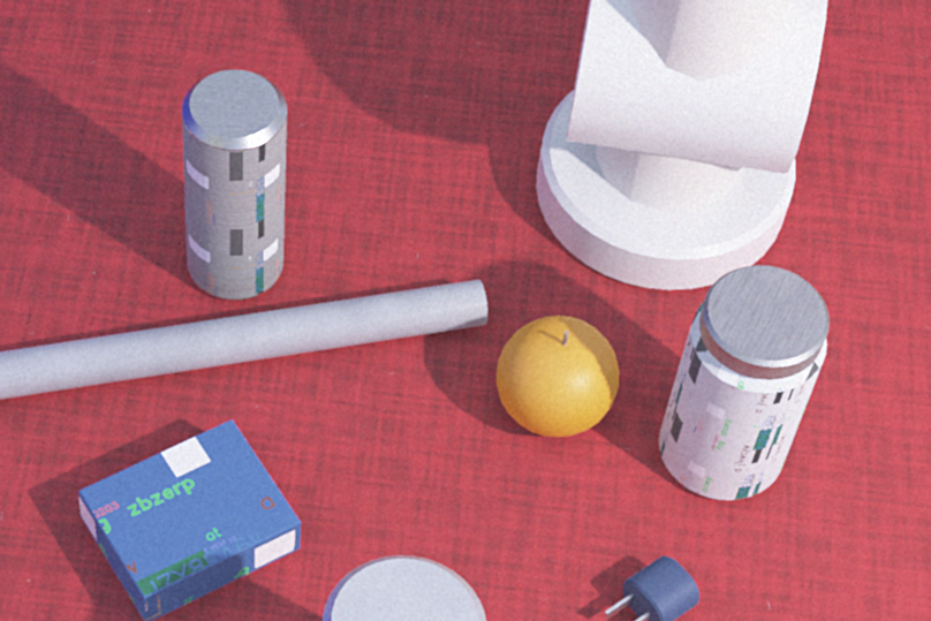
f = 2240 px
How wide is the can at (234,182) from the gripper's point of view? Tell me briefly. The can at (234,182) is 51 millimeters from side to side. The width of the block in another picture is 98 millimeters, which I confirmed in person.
51 millimeters, as you mentioned.
